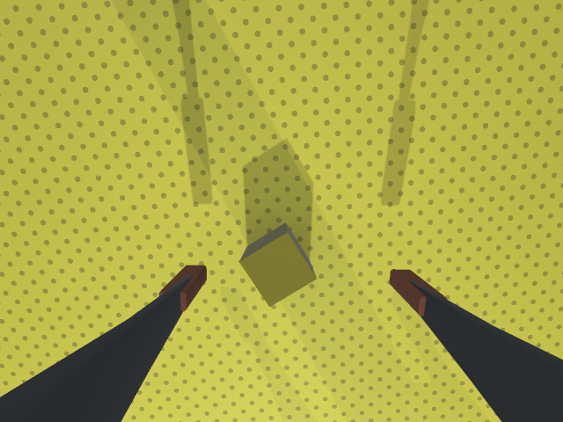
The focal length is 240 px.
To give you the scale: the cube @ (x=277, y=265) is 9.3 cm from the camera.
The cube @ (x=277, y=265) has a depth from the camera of 9.3 cm.
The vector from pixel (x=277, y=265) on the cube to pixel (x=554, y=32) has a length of 15.9 cm.
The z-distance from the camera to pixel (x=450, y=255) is 11.7 cm.
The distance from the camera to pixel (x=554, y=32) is 10.4 cm.
